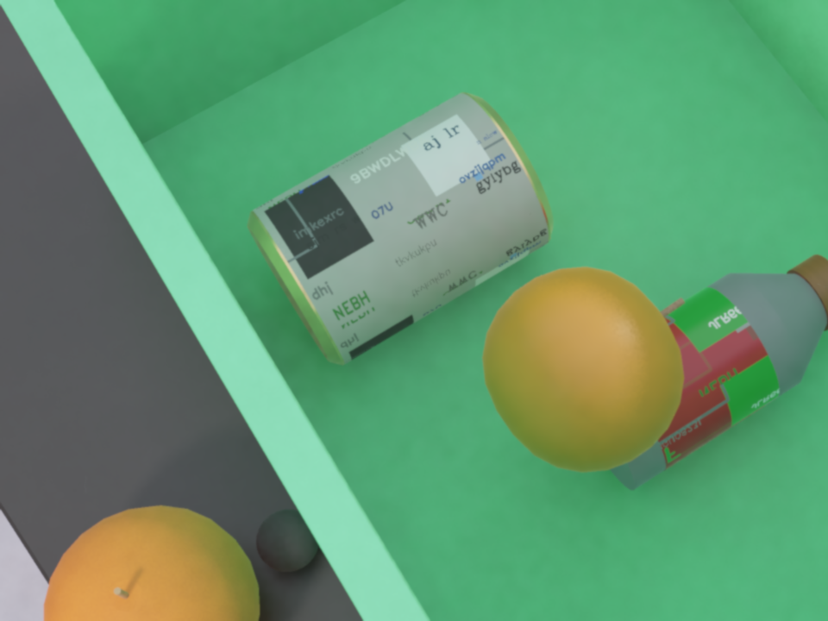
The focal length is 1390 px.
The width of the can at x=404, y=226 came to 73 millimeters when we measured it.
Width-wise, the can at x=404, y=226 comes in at 73 millimeters.
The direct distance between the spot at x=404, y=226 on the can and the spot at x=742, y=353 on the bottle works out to 145 millimeters.
